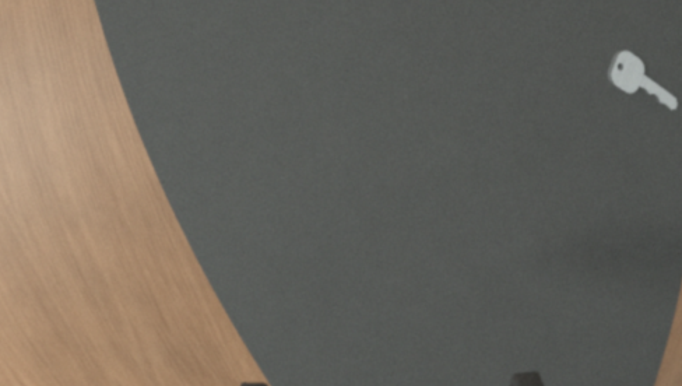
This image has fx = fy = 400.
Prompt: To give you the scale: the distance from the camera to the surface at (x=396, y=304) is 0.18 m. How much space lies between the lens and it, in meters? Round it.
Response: 0.18 m

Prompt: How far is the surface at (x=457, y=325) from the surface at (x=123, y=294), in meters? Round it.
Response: 0.17 m

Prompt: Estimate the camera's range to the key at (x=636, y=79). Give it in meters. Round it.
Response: 0.13 m

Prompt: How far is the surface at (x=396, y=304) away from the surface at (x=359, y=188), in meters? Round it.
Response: 0.06 m

